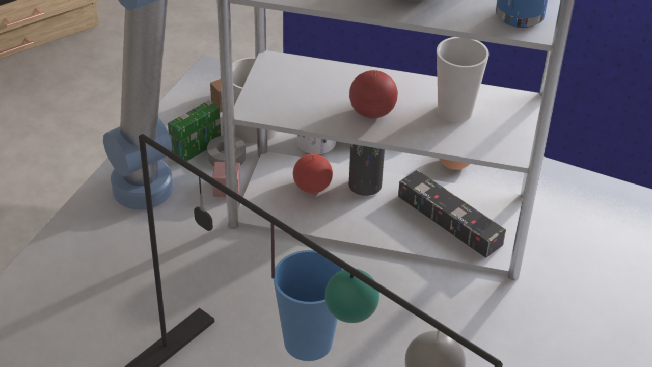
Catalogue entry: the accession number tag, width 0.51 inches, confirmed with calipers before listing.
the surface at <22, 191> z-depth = 115.1 inches
